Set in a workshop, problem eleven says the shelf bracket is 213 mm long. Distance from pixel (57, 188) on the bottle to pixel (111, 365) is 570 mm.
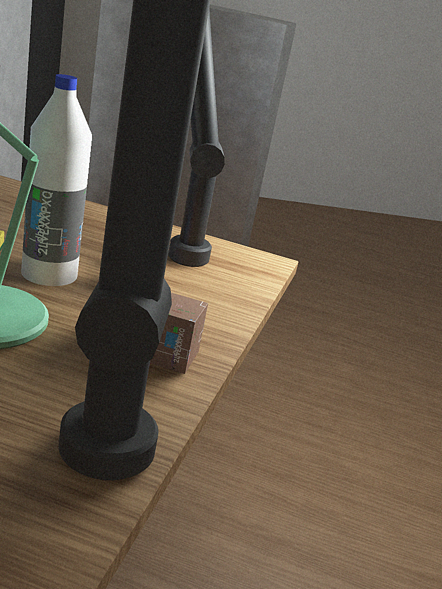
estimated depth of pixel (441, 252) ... 4609 mm
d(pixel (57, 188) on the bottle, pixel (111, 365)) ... 570 mm
